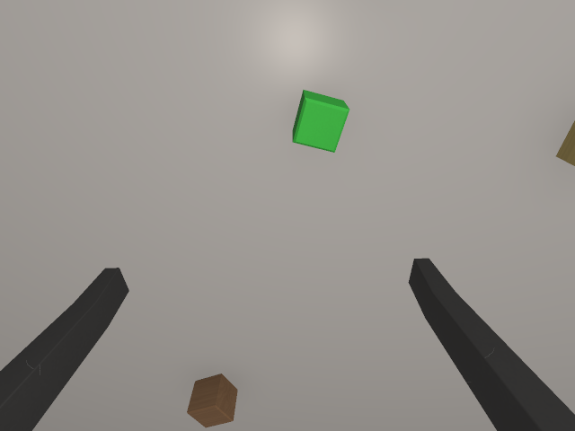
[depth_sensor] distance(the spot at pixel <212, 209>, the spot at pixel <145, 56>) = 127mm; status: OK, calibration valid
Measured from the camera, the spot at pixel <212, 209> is 279mm away.
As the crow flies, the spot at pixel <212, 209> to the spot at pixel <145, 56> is 127mm.
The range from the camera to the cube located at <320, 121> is 206mm.
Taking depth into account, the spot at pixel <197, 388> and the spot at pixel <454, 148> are 413mm apart.
